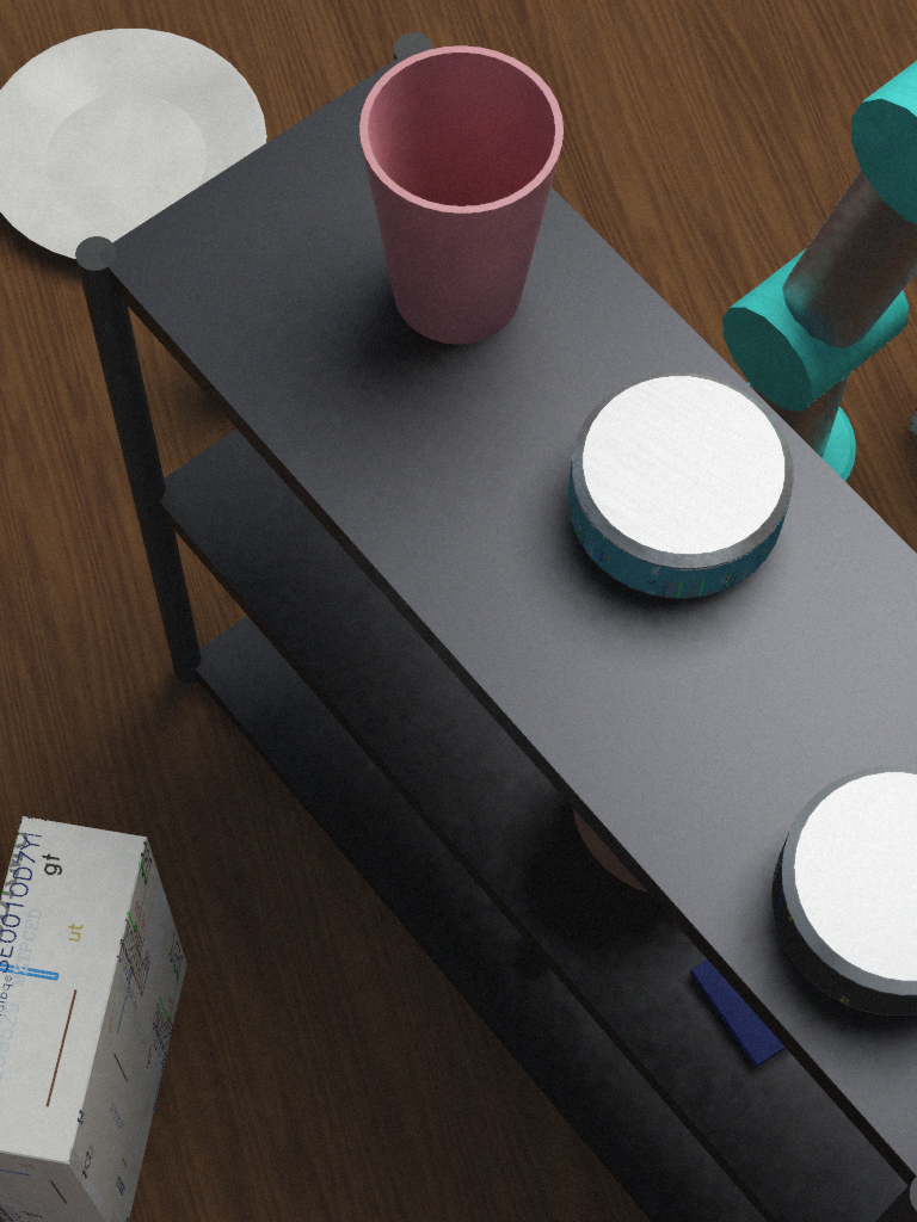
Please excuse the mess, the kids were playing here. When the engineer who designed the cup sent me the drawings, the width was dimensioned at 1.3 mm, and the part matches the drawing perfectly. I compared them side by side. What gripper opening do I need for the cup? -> That 1.3 mm doesn't fit this picture. I'd estimate 70 mm.
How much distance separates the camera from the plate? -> Around 1527 mm.
